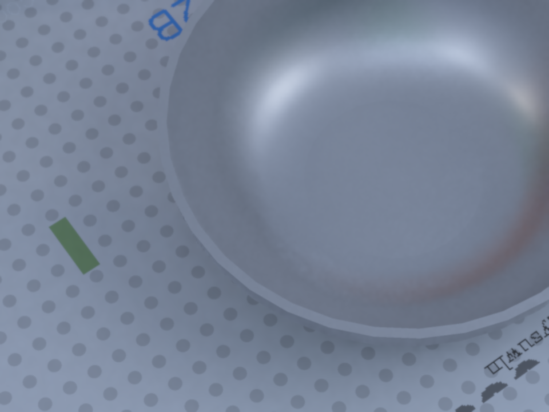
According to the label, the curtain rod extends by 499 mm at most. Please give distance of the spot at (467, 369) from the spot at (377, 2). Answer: 130 mm
